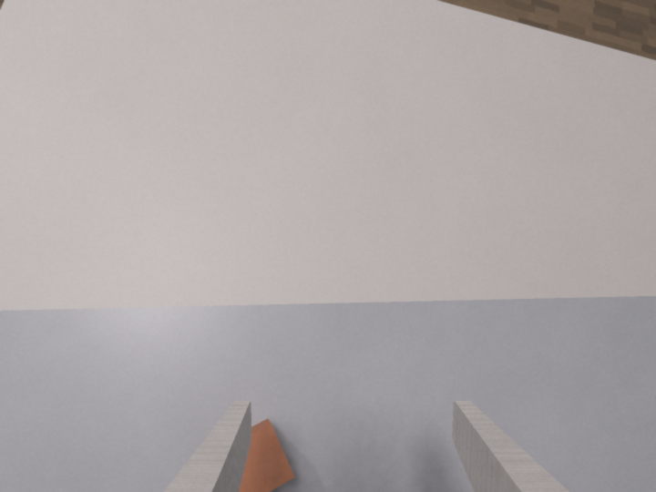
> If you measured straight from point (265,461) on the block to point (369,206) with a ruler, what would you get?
0.161 metres.
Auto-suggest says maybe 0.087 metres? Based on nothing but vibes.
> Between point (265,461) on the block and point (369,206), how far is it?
0.161 metres.
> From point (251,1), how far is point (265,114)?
0.089 metres.
